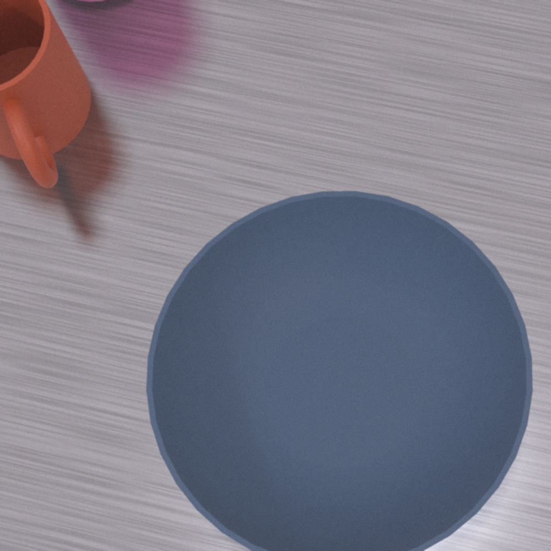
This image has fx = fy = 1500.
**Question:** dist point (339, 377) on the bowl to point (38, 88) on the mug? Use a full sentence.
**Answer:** Measured point to point, point (339, 377) on the bowl and point (38, 88) on the mug are 8.5 inches apart.

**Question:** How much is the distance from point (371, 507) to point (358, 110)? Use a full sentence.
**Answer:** The 3D distance between point (371, 507) and point (358, 110) comes to 8.7 inches.

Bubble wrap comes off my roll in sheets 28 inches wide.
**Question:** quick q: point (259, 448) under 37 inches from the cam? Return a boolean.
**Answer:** true

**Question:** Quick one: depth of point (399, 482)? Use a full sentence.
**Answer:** The distance from the camera to point (399, 482) is 30.4 inches.

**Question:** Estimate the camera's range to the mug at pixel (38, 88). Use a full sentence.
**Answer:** The range from the camera to the mug at pixel (38, 88) is 30.5 inches.

